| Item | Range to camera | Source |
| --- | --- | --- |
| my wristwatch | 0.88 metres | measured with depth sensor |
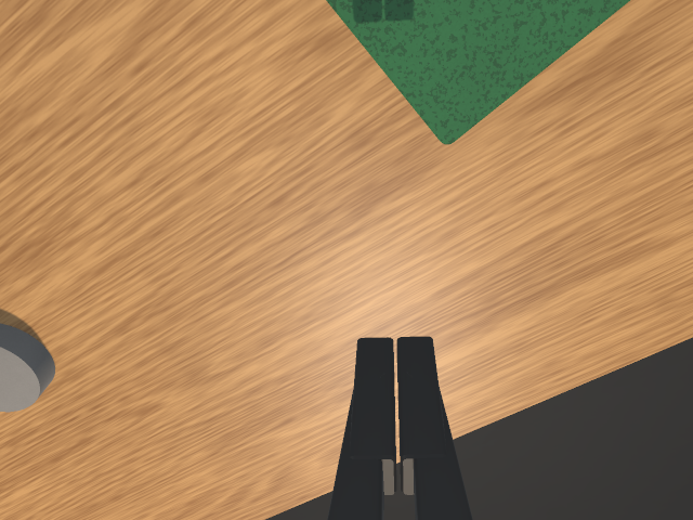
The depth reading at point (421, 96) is 0.16 metres.
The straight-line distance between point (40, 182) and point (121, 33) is 0.08 metres.
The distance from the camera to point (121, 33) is 0.19 metres.
